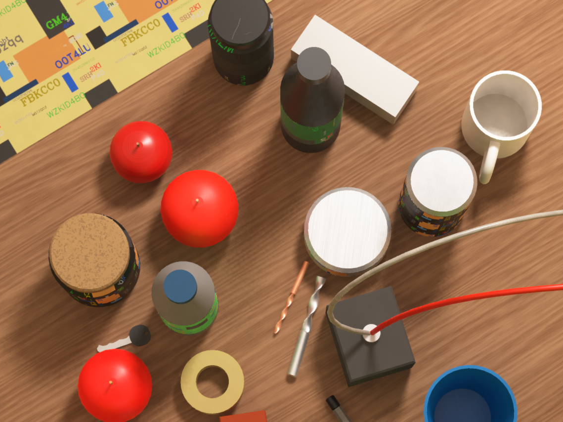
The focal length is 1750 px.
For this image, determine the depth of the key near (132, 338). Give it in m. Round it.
Around 1.7 m.
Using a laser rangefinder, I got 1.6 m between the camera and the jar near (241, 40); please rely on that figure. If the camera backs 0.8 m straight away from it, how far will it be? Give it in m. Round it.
2.4 m.
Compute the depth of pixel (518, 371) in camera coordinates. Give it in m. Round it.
Around 1.7 m.
